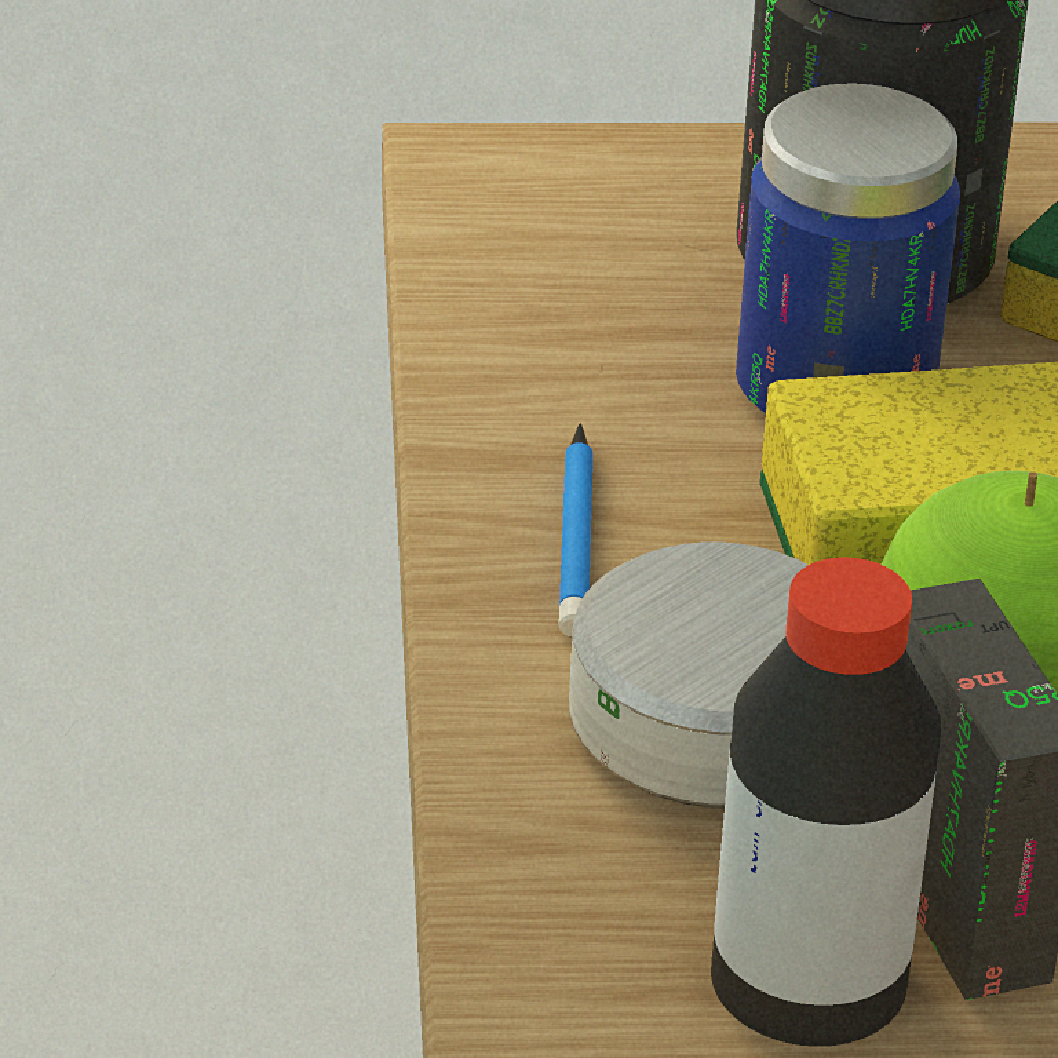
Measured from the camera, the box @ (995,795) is 95 cm away.
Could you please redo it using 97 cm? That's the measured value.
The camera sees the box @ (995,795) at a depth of 97 cm.
